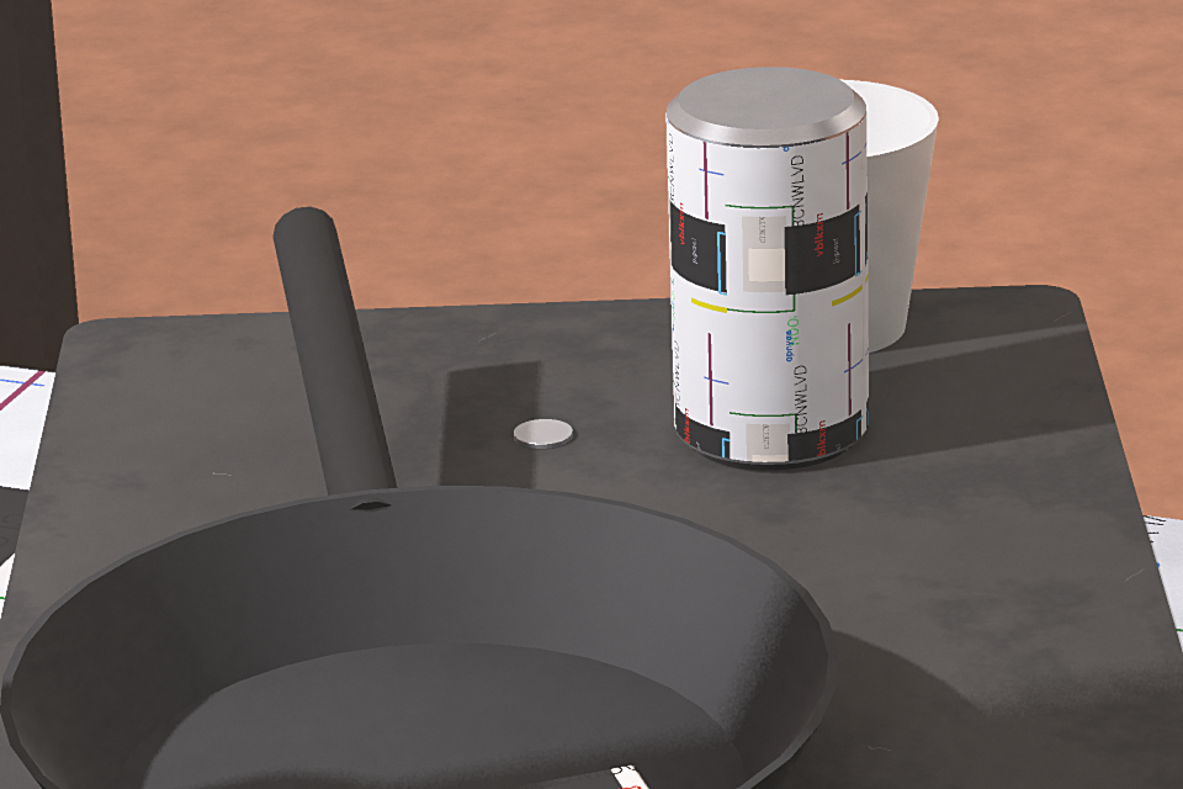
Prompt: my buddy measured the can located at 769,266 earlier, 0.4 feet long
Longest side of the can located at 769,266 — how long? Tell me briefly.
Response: It's 0.4 feet long.

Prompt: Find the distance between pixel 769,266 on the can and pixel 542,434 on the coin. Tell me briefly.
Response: 0.3 feet

